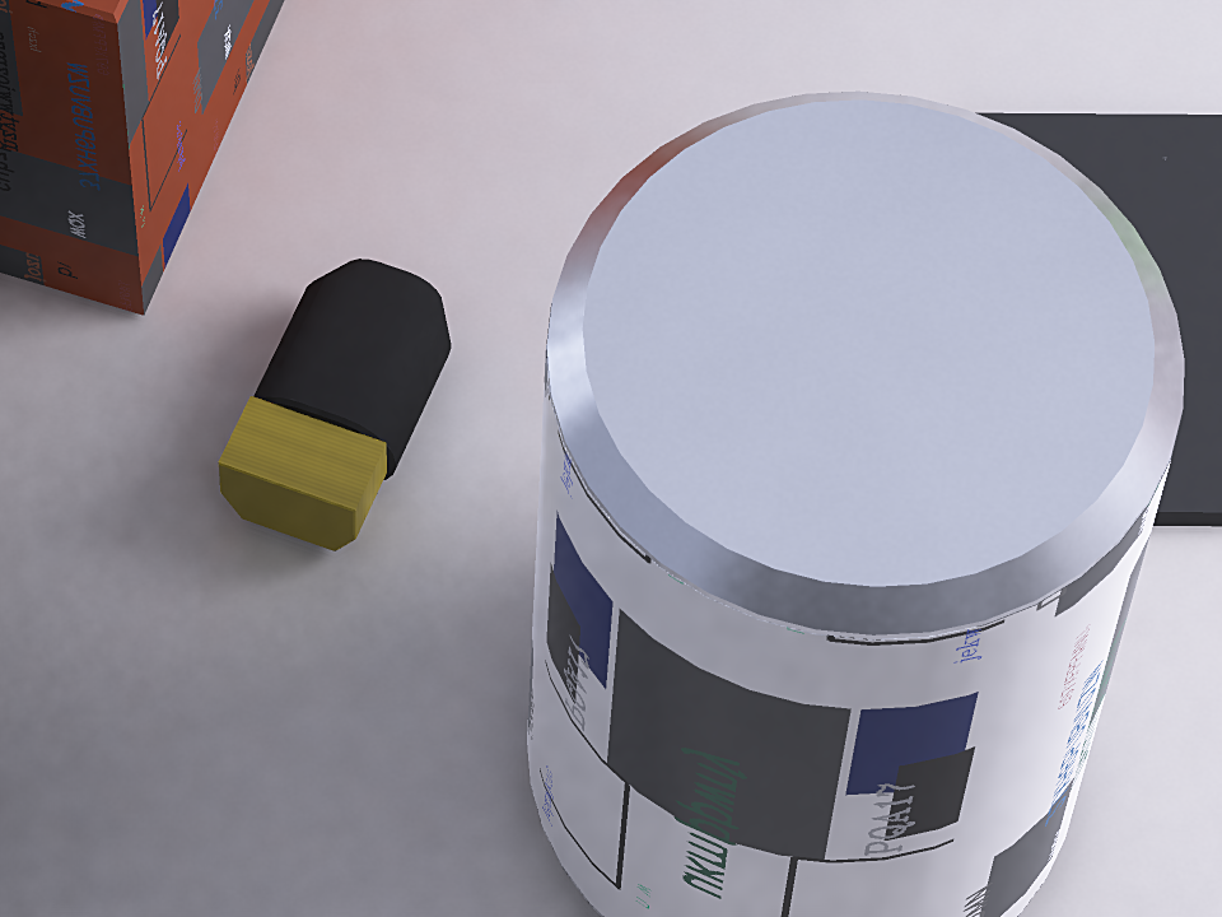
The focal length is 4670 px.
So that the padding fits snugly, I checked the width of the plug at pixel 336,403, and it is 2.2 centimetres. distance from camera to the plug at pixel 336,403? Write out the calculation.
Actual size ≈ 2.2 cm (from the question)
Opposite edges: (267, 366), (410, 436)
Size in the image = √((410 - 267)² + (436 - 366)²) = 159 px
Distance = focal length × actual size / size in the image = 4670 × 2.2 / 159 = 64.6 cm
